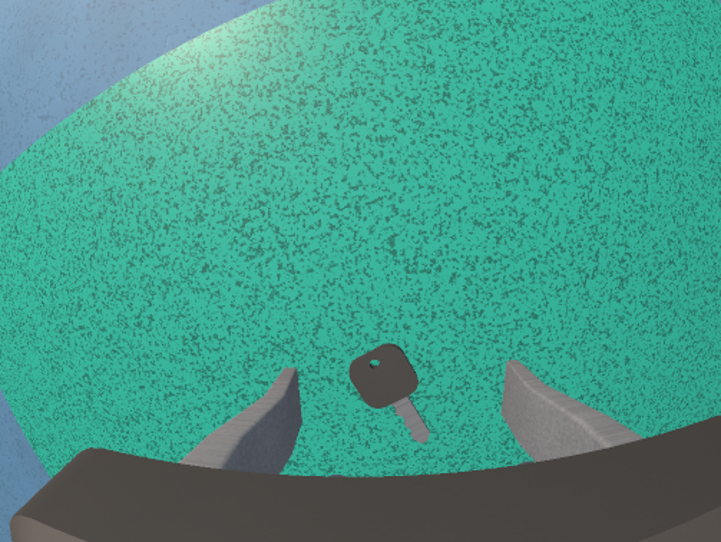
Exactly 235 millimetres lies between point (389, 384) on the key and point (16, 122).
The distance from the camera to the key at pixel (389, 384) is 158 millimetres.
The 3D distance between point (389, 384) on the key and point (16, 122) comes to 235 millimetres.
